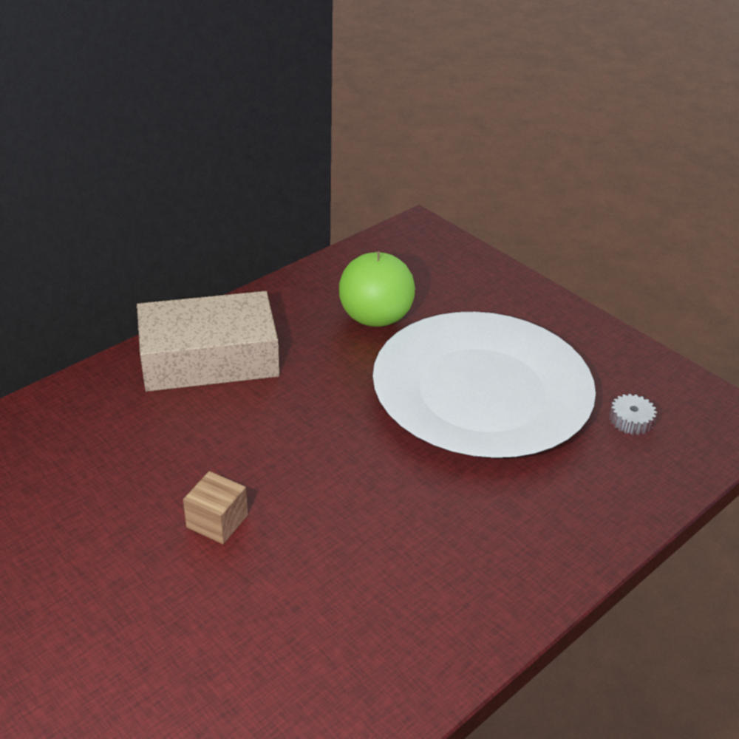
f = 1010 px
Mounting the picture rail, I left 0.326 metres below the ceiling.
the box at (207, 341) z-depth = 0.962 metres
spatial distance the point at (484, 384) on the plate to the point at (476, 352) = 0.049 metres
